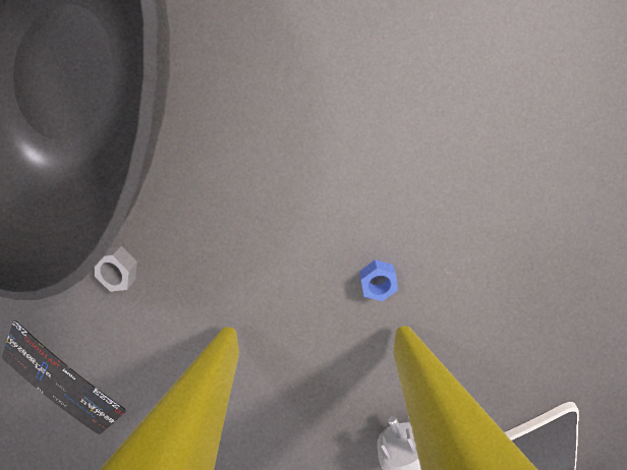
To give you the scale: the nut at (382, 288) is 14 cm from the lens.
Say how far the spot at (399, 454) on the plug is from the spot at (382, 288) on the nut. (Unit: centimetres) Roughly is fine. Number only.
9

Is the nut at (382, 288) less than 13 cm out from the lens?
No

